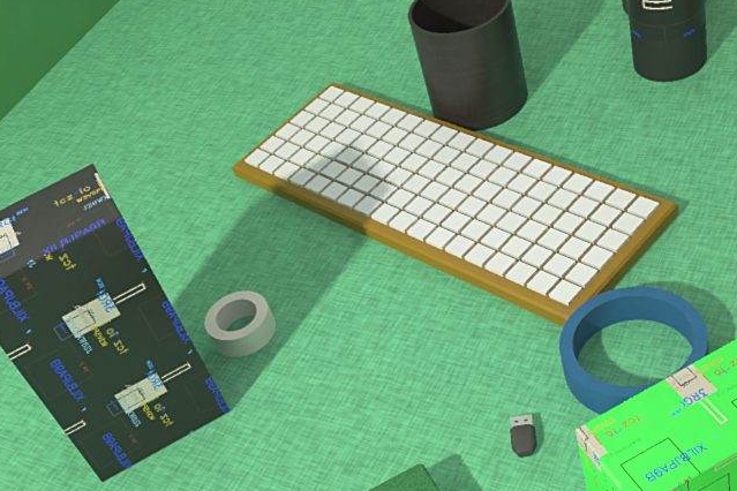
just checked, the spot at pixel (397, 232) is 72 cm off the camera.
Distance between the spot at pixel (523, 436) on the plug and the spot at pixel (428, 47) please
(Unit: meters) It comes to 0.294 m.
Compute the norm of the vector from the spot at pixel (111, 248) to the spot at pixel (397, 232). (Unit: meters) It comes to 0.217 m.
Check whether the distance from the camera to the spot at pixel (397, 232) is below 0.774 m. yep
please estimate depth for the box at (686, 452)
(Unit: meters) That's 0.496 m.
